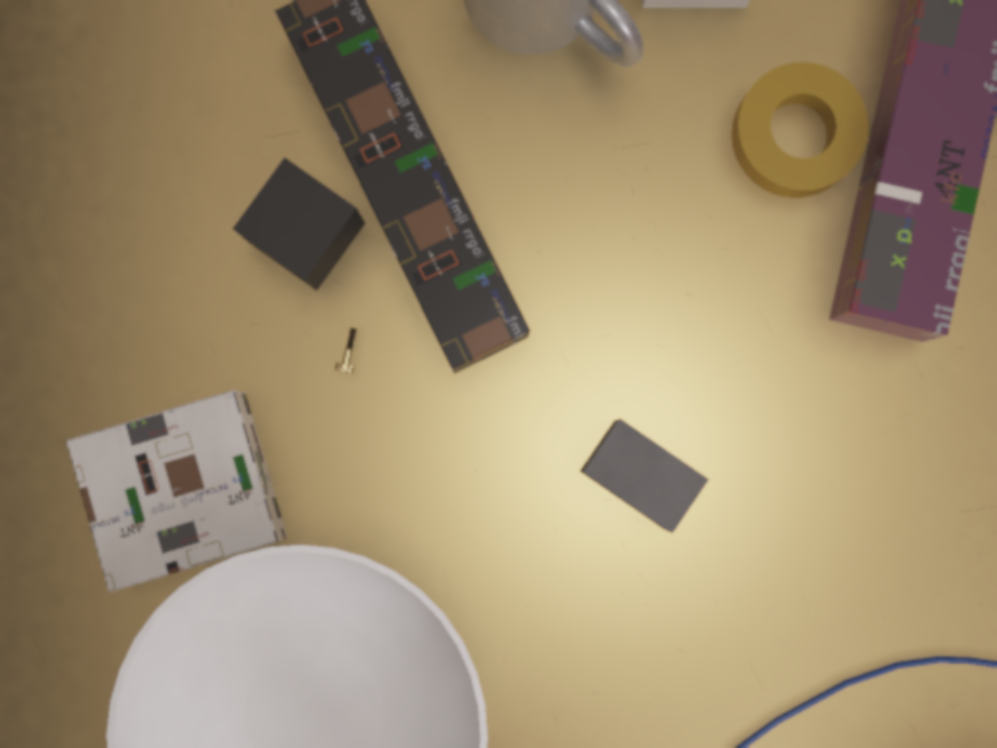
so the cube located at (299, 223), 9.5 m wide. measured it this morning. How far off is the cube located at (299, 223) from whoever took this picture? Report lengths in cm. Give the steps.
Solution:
9.5 m can't be right, so I'll go by the picture.
Real size: about 5.0 cm
Endpoints: (257, 193), (342, 253)
Apparent size = sqrt((342 - 257)^2 + (253 - 193)^2) = 104 px
Focal length: about 1300 px
Depth = focal length * real size / apparent size = 1300 * 5.0 / 104 = 62.5 cm
